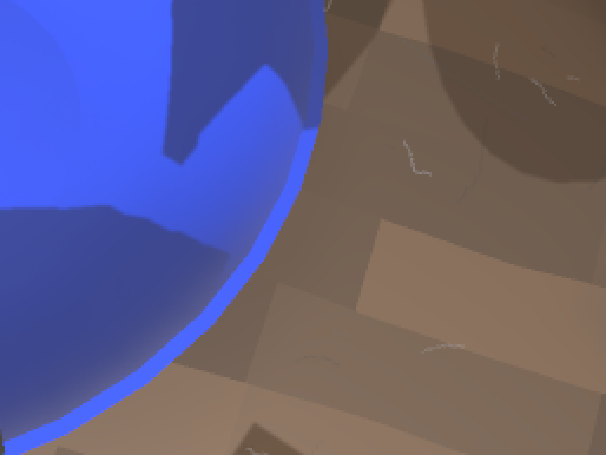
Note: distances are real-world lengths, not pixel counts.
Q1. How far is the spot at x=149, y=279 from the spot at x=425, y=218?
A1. About 7.5 cm

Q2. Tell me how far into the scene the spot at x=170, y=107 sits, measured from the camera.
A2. About 23.7 cm

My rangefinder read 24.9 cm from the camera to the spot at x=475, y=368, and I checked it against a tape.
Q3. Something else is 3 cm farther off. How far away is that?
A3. 27.9 cm

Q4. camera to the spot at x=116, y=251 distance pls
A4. About 23.6 cm

